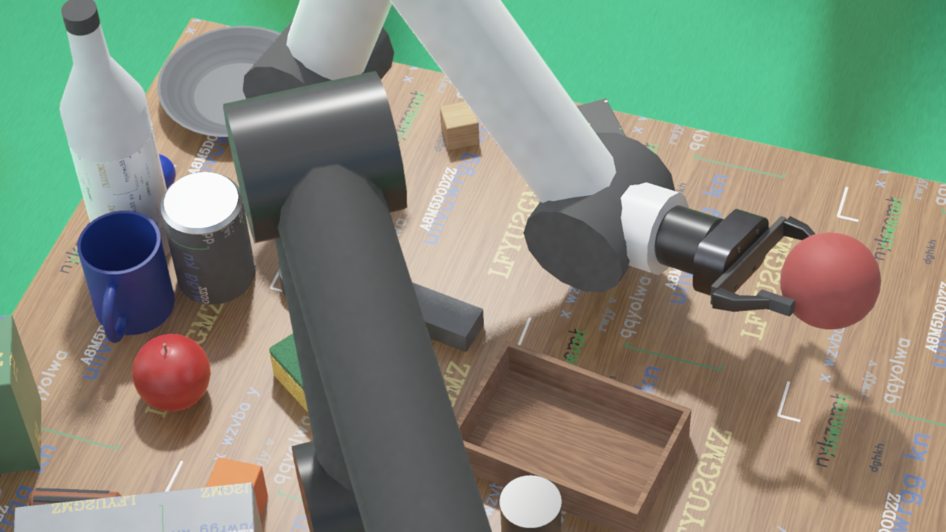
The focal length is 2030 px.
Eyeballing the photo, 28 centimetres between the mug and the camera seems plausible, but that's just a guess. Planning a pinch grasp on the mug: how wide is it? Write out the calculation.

Depth: about 183.3 cm
Opposite edges: (87, 284), (166, 262)
Span in pixels = sqrt((166 - 87)^2 + (284 - 262)^2) = 82 px
Physical span = depth * span in pixels / focal length = 183.3 * 82 / 2030 = 7.4 cm
